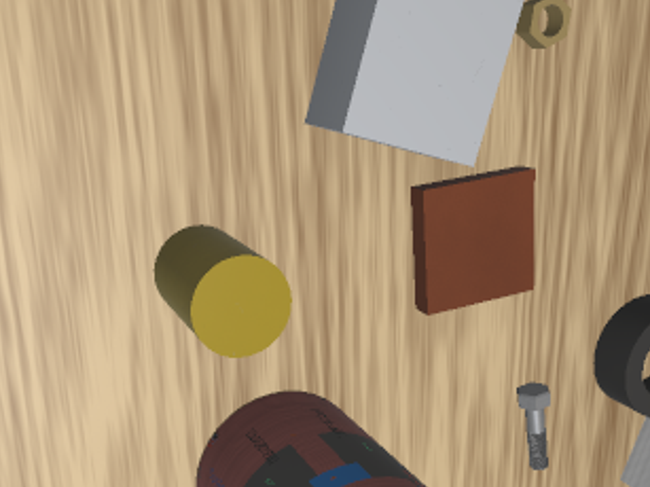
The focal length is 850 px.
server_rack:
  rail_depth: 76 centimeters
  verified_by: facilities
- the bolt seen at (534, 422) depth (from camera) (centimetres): 35.4
